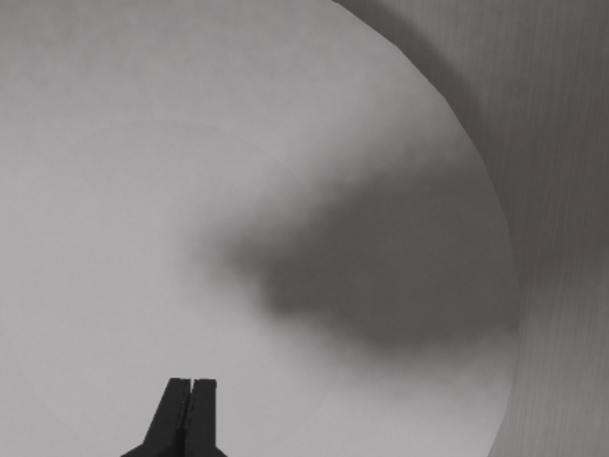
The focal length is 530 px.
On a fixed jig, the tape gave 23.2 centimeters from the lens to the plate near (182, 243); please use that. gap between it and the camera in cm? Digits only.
23.2
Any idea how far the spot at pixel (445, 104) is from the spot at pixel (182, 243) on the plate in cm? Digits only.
12.2
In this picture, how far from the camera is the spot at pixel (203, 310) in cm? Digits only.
23.7
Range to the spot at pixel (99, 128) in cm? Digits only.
22.4
